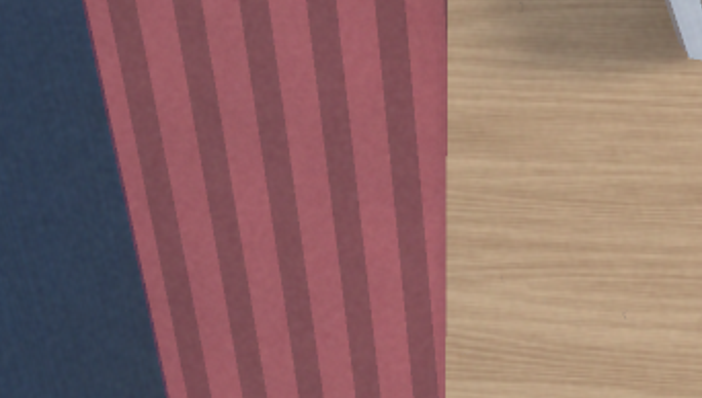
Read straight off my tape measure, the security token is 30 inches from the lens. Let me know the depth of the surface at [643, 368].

9.5 inches

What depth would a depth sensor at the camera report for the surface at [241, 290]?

10.1 inches

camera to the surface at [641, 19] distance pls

8.2 inches

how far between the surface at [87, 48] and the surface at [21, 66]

3 inches

